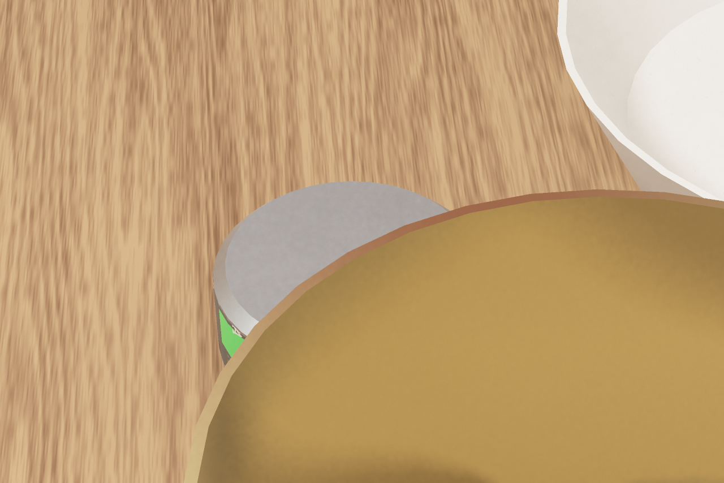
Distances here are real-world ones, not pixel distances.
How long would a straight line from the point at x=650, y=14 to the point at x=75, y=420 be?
27.8 cm.

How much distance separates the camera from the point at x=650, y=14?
75.3 cm.

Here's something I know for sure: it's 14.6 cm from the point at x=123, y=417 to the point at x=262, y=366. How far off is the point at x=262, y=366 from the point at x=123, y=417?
14.6 cm.

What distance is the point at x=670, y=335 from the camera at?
54.3 cm.

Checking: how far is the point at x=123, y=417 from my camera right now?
62 cm.

